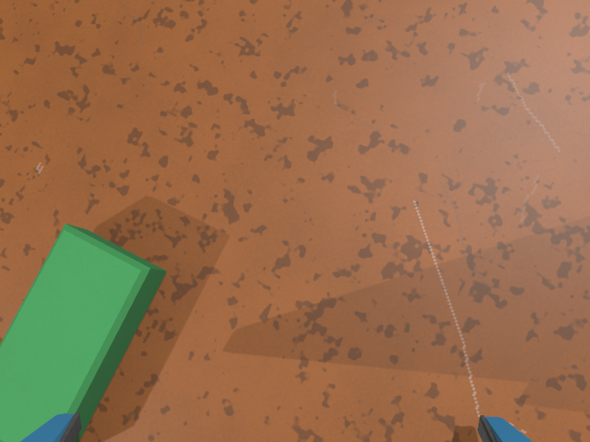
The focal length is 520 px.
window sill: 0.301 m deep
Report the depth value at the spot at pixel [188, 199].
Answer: 0.152 m
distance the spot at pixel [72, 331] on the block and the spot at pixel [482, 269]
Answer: 0.109 m
